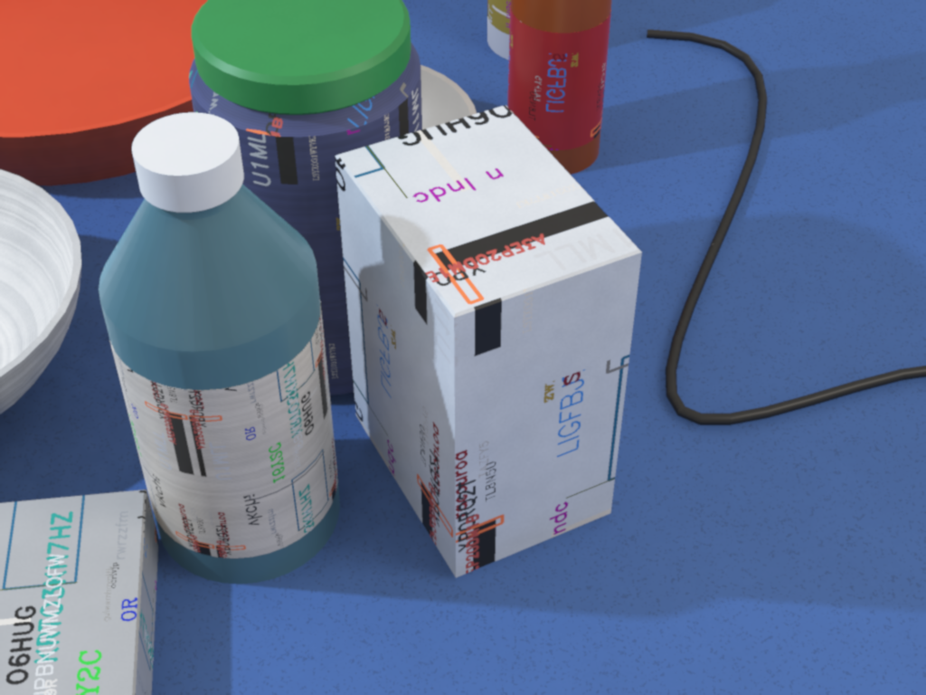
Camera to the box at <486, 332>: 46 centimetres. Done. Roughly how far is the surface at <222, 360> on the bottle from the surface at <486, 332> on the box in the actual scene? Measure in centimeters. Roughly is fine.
9 centimetres
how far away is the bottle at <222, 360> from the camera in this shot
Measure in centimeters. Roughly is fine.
46 centimetres
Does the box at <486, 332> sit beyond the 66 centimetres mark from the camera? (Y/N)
N
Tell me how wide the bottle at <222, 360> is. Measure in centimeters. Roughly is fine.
7 centimetres
